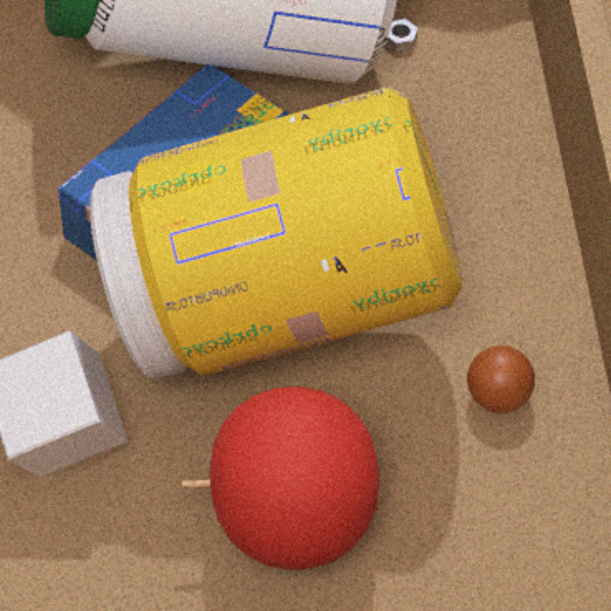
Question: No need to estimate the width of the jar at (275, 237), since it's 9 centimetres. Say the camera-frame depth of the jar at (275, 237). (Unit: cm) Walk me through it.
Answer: Real span ≈ 9.0 cm (as stated)
Edges: (241, 130), (303, 346)
Apparent span = √((303 - 241)² + (346 - 130)²) = 225 px
Focal length ≈ 2350 px
Distance = focal length × real span / apparent span = 2350 × 9.0 / 225 = 94.0 cm
